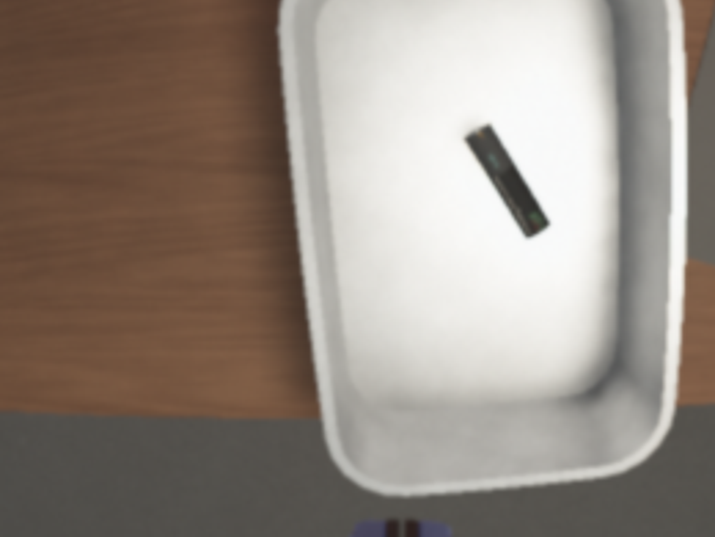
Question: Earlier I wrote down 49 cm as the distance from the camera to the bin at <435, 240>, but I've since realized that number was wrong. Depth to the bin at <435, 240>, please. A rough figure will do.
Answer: 38 cm

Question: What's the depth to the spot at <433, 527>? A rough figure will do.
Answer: 11 cm

